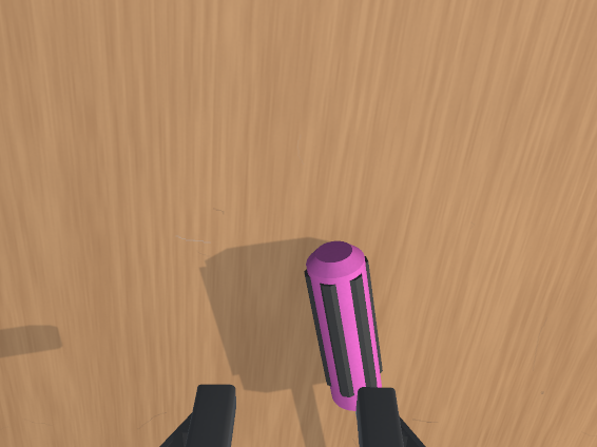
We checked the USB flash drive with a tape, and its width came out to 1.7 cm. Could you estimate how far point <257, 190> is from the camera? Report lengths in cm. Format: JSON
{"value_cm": 16.7}
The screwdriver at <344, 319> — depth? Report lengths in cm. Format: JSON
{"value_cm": 17}
